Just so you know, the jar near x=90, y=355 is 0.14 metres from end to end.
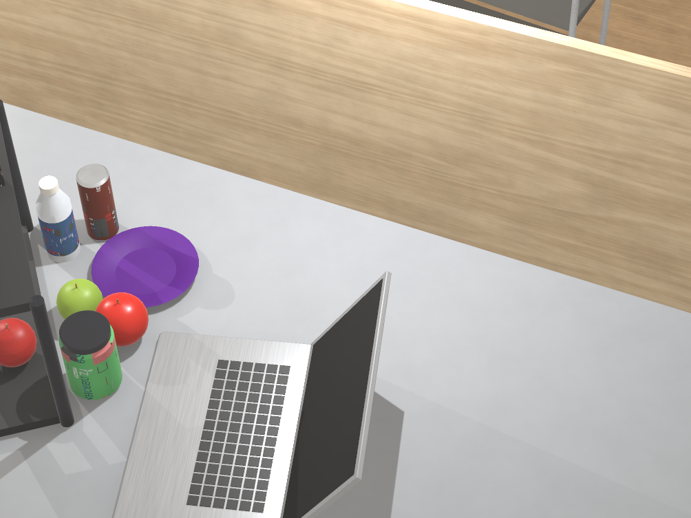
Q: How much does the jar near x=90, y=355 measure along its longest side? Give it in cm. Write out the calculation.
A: True size ≈ 14.0 cm, as given
There's nothing to calculate: the length is 14.0 cm.
